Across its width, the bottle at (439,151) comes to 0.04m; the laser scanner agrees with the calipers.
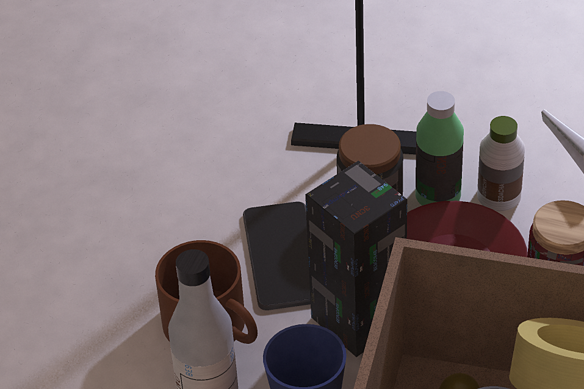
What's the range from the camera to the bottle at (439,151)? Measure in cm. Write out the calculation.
Physical size = 4.0 cm (your figure)
Opposite edges: (416, 147), (463, 148)
Size in the image = √((463 − 416)² + (148 − 147)²) = 47 px
Focal length ≈ 1710 px
Depth = focal length × physical size ÷ size in the image = 1710 × 4.0 ÷ 47 = 145.5 cm
